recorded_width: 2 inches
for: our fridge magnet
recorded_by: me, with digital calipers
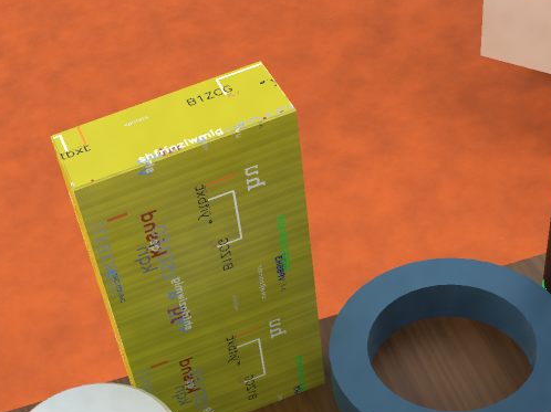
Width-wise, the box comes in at 4 inches.
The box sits 17 inches from the camera.
